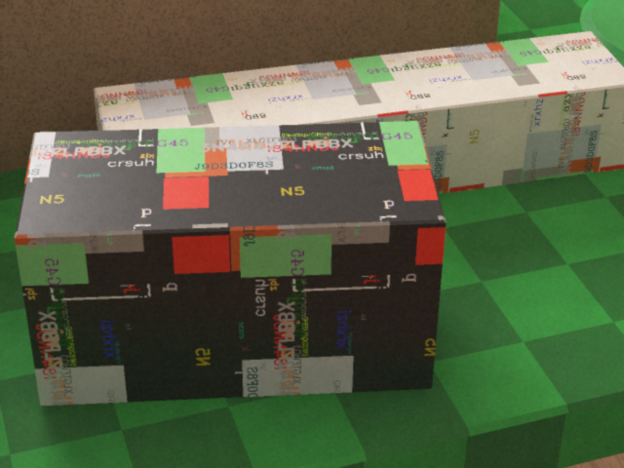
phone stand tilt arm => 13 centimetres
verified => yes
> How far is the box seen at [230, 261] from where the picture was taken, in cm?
38.9 centimetres
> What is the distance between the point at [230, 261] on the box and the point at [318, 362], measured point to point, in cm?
5 centimetres
